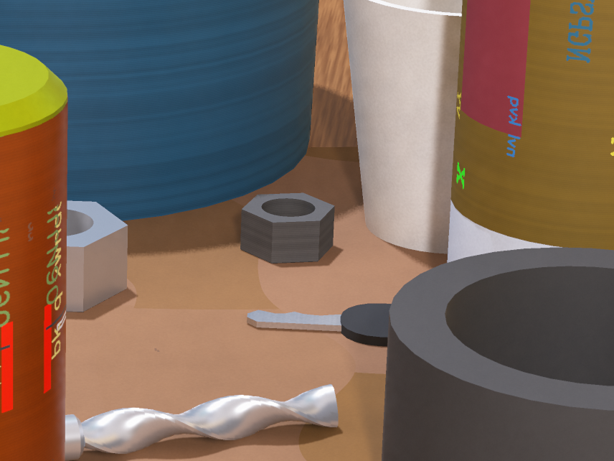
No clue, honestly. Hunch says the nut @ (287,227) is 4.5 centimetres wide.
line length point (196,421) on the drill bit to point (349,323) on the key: 9 centimetres
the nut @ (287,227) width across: 2.9 centimetres
